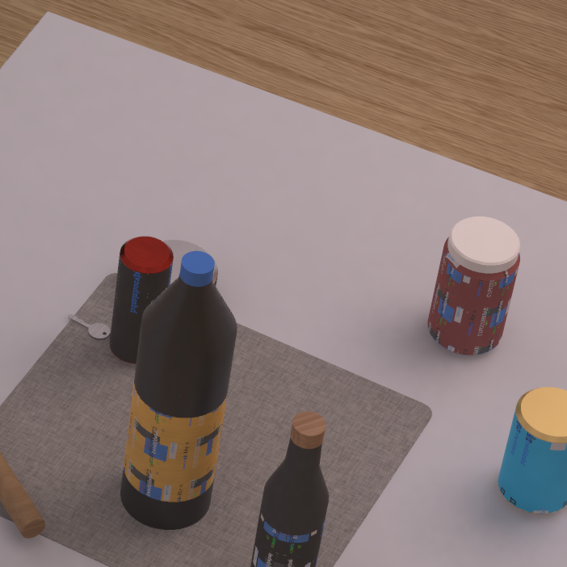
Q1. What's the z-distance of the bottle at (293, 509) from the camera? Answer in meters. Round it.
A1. 2.7 m

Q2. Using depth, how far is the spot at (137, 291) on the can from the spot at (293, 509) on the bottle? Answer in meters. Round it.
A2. 0.3 m

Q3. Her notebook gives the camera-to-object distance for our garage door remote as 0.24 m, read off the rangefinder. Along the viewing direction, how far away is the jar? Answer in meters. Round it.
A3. 3 m

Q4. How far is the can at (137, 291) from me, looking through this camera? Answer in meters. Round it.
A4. 3 m

